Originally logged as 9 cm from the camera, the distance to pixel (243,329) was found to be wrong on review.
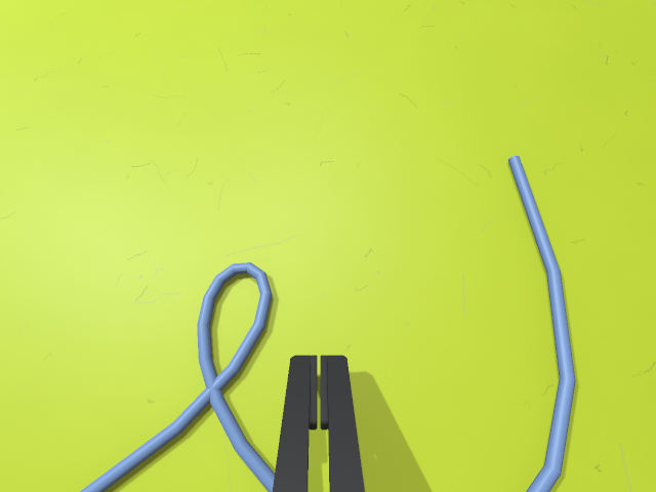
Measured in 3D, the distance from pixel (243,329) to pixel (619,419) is 14.1 cm.
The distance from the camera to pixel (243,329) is 13.5 cm.
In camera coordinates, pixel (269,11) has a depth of 21 cm.
